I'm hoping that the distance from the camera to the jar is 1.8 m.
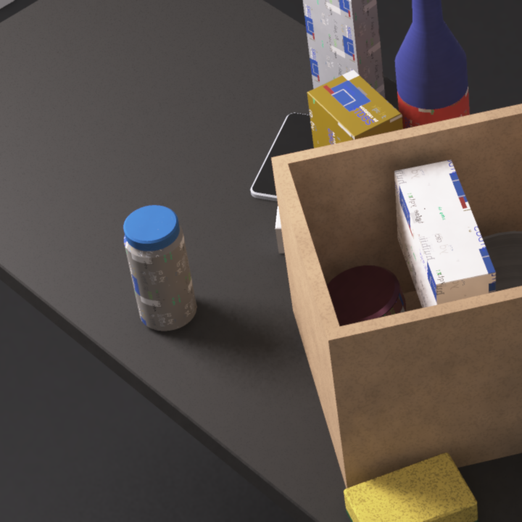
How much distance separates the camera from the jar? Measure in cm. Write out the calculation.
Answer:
True size: about 6.0 cm
Edge pixels: (131, 273), (188, 262)
Size in pixels = sqrt((188 - 131)^2 + (273 - 262)^2) = 58 px
Focal length: about 2190 px
Depth = focal length * true size / size in pixels = 2190 * 6.0 / 58 = 226.6 cm
